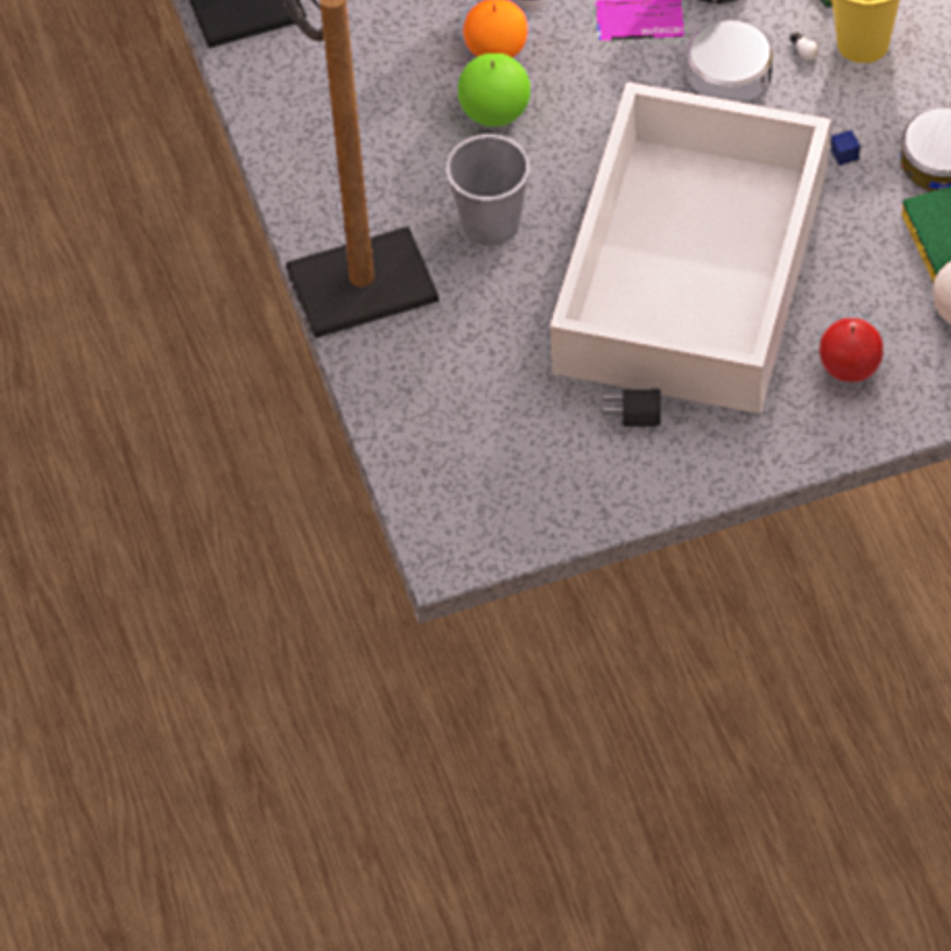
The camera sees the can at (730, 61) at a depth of 12.4 feet.
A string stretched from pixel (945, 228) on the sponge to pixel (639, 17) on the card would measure 1.3 feet.
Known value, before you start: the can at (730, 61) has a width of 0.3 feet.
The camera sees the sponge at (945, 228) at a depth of 13.2 feet.
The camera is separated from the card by 13.9 feet.
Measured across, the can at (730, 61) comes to 0.3 feet.
